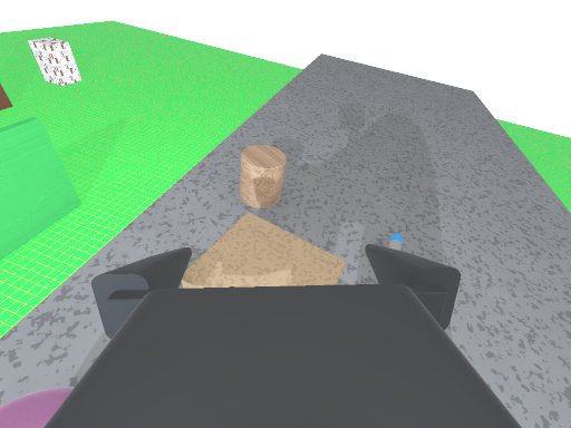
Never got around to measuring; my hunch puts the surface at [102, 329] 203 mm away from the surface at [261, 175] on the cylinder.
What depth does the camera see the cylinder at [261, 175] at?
roughly 280 mm
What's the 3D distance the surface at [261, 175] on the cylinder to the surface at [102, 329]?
roughly 189 mm
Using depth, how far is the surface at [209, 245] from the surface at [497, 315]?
roughly 291 mm
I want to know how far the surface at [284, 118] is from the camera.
roughly 512 mm
